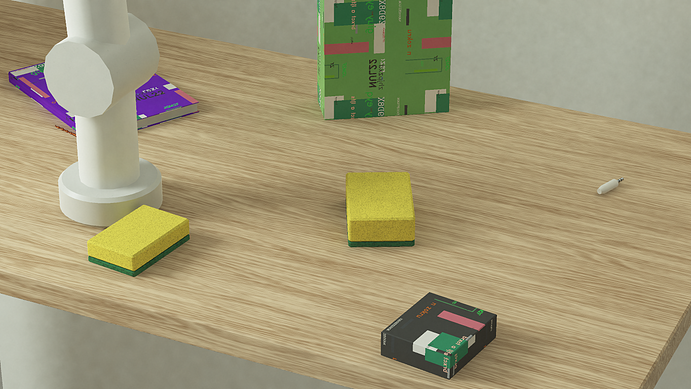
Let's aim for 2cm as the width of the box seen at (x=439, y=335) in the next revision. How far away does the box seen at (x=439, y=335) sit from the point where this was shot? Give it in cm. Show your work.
Actual span ≈ 8.4 cm
Edges: (394, 320), (481, 350)
Apparent span = sqrt((481 - 394)^2 + (350 - 320)^2) = 92 px
Focal length ≈ 1810 px
Depth = focal length * actual span / apparent span = 1810 * 8.4 / 92 = 165.3 cm
